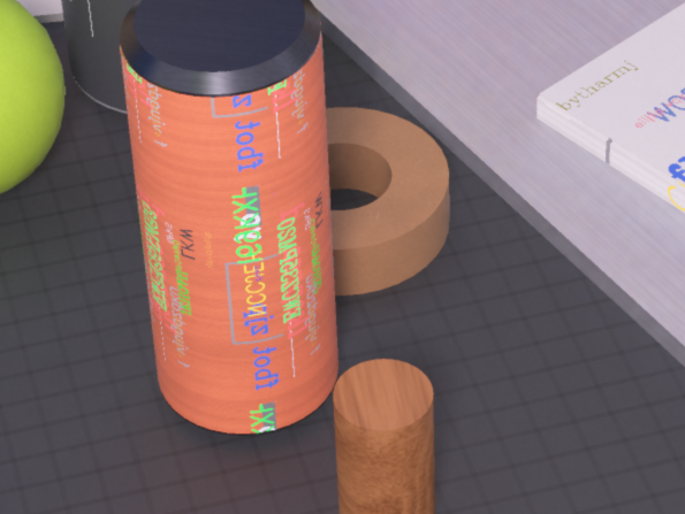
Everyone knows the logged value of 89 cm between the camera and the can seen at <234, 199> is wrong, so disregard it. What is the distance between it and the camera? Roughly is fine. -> 70 cm
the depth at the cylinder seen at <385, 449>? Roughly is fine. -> 71 cm
